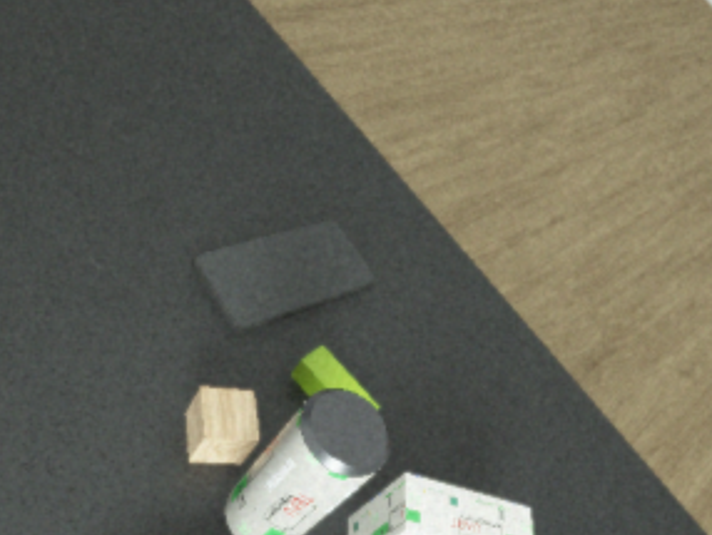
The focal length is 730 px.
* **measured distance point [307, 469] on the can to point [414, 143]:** 78in
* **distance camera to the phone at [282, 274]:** 24in
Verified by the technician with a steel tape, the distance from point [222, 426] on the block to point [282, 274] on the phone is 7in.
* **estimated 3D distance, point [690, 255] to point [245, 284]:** 96in
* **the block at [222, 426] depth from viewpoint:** 18in
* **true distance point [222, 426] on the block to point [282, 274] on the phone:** 7in
